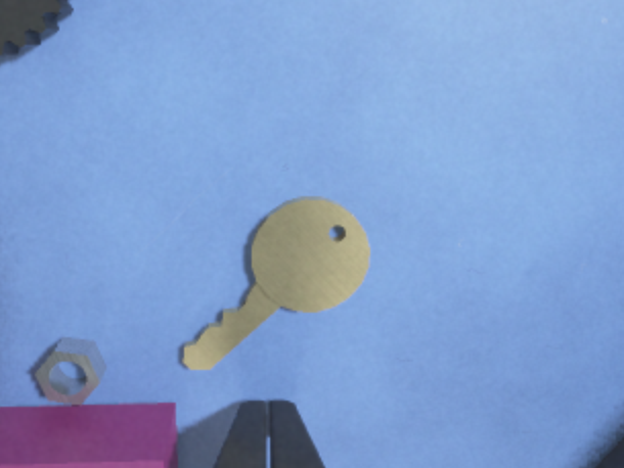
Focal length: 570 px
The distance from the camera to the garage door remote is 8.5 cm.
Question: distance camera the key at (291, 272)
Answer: 13.5 cm, roughly.

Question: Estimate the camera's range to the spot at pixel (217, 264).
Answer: It's about 13.6 cm away.

